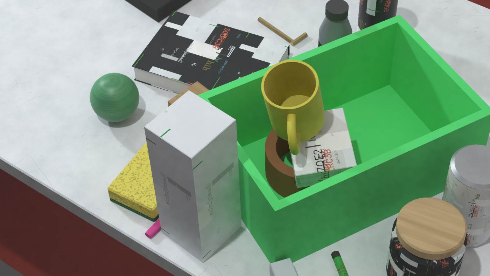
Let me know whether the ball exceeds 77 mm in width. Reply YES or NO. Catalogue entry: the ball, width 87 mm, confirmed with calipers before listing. YES
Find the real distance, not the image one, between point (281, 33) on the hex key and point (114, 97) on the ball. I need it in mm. 380 mm
